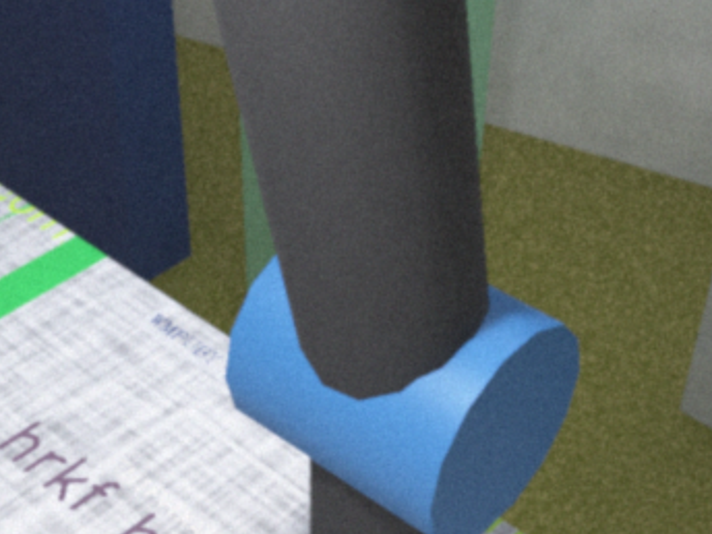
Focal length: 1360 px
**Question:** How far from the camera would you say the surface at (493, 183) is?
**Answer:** 2.516 metres

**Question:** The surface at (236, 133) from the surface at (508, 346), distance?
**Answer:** 2.229 metres

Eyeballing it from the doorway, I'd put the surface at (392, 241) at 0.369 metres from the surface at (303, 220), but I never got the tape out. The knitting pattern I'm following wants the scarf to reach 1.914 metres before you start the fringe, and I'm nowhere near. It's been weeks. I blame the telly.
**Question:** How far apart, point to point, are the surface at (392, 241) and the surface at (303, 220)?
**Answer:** 0.026 metres

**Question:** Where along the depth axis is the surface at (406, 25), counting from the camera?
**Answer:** 0.334 metres

